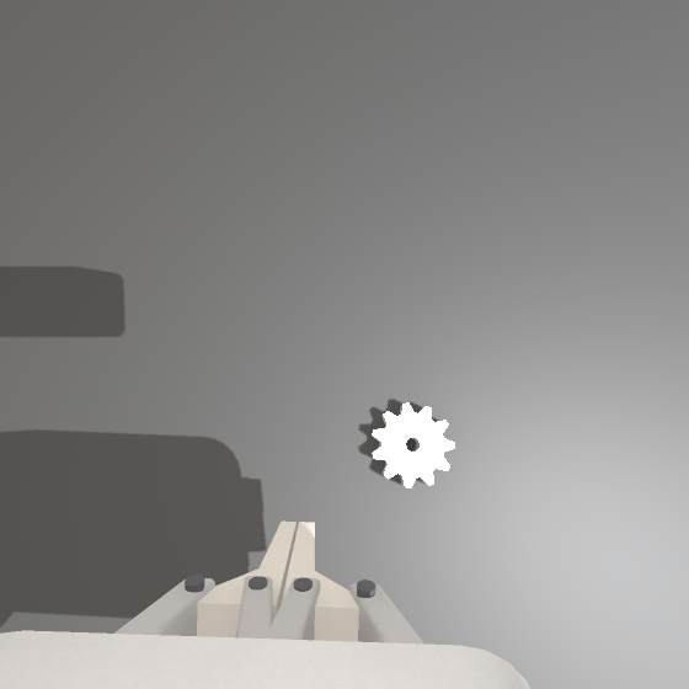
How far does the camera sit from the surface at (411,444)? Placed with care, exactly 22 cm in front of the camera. 22 cm.
